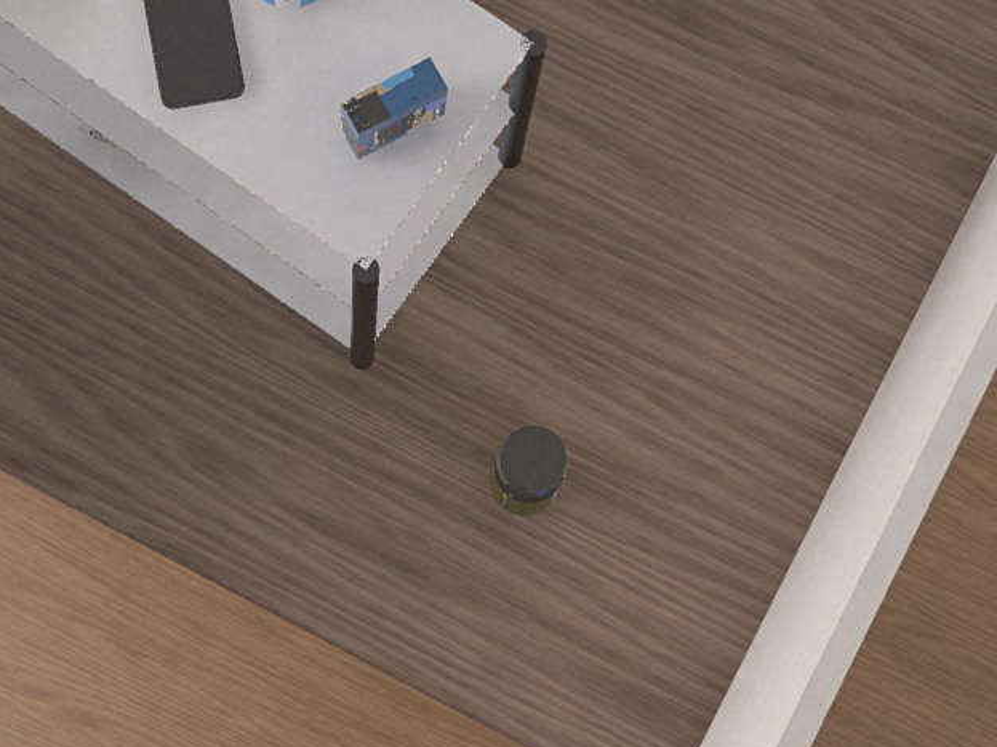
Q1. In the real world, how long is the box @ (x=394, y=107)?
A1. 0.09 m.

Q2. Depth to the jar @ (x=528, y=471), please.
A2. 2.33 m.

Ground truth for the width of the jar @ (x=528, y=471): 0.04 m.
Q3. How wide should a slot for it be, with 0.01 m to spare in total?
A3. 0.05 m.

